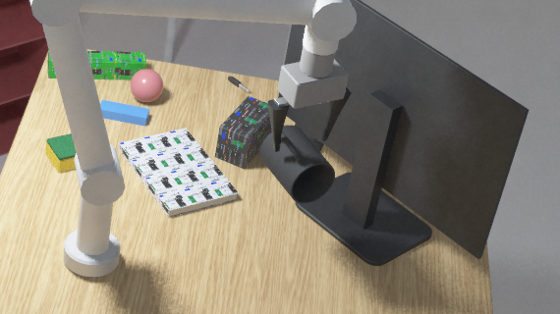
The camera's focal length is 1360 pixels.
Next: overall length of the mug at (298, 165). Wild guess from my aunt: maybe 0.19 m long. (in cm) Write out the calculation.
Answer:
Depth ≈ 229.3 cm
Opposite edges: (281, 143), (322, 195)
Apparent span = √((322 - 281)² + (195 - 143)²) = 66 px
Physical span = depth × apparent span / focal length = 229.3 × 66 / 1360 = 11.1 cm
